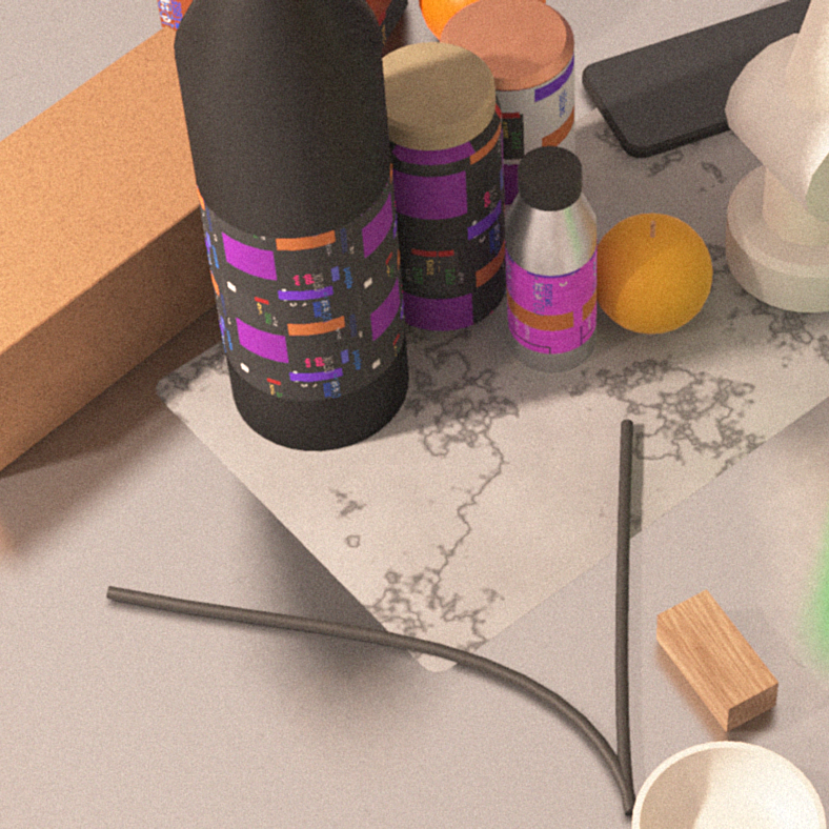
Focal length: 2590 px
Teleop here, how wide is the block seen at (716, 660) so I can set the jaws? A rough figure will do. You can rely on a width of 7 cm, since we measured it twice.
7 cm
